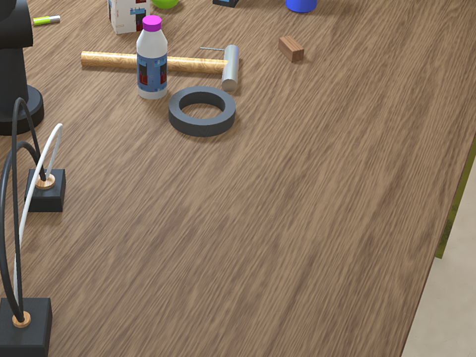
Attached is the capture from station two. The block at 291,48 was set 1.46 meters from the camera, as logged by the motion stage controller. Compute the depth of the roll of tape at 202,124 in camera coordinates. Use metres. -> 1.29 meters
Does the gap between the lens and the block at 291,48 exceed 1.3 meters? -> yep
